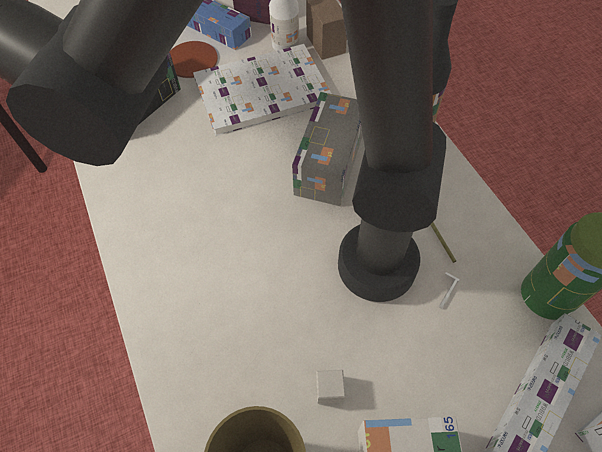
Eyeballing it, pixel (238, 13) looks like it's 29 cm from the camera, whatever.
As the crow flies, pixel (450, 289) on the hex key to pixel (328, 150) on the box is 23 cm.
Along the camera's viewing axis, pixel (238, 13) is 83 cm out.
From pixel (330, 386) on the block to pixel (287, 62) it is 52 cm.
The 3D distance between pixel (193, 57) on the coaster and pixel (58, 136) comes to 55 cm.
